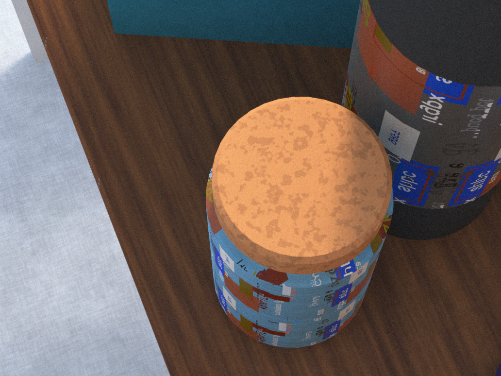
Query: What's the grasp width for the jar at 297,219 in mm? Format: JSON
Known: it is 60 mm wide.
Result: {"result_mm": 60}
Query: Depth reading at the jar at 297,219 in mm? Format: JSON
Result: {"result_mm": 336}
